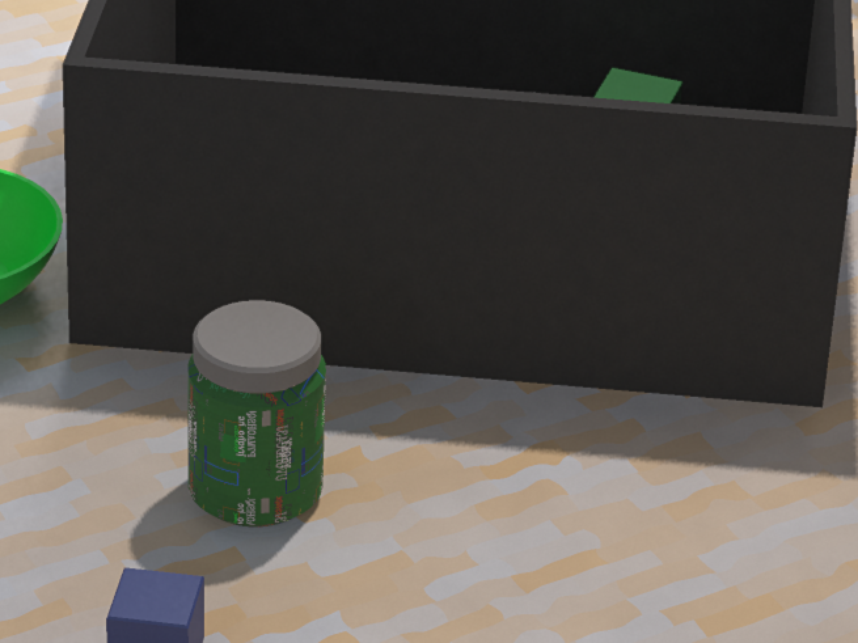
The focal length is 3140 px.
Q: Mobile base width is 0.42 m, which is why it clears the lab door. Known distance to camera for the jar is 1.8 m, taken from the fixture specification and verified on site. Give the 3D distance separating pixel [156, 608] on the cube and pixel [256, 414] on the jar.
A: Straight line: 0.14 m.
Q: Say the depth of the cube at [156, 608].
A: That's 1.71 m.
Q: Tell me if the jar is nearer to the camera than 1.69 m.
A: no
